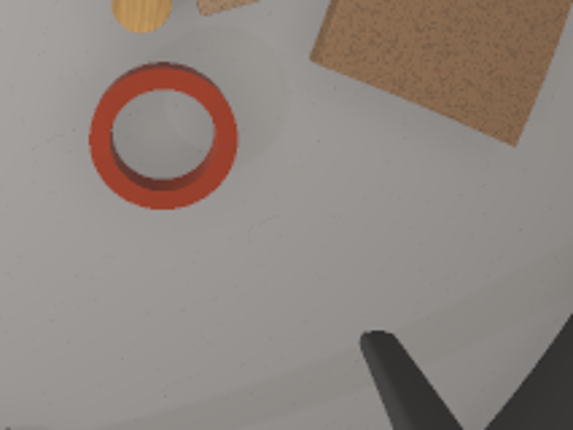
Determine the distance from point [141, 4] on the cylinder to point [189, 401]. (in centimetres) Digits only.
37.2
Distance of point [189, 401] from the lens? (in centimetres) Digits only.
53.7
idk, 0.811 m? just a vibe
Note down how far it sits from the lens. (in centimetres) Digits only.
53.7
